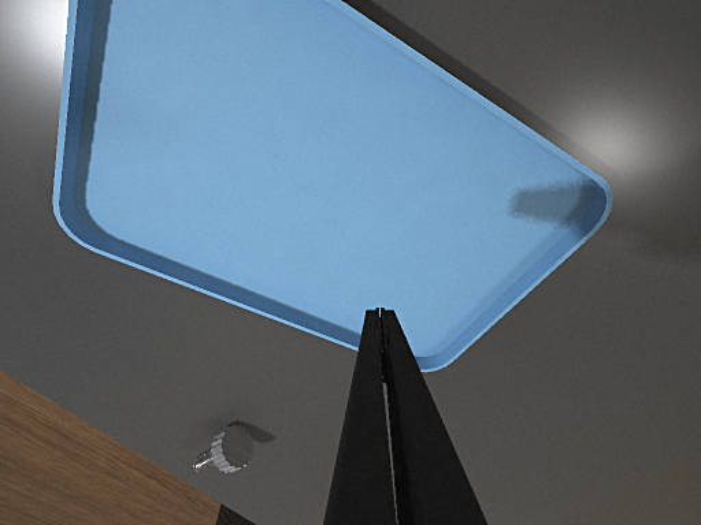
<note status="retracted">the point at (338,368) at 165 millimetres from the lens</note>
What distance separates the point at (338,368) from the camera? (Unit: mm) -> 301
